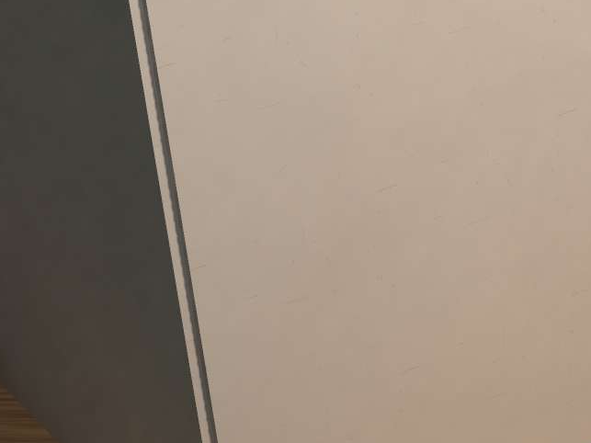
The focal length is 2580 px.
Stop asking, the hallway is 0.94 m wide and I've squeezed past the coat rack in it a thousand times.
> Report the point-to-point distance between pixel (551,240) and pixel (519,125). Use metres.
roughly 0.066 m
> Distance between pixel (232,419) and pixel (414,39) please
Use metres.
Just about 0.184 m.
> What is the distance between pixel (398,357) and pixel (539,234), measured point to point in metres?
approx 0.087 m
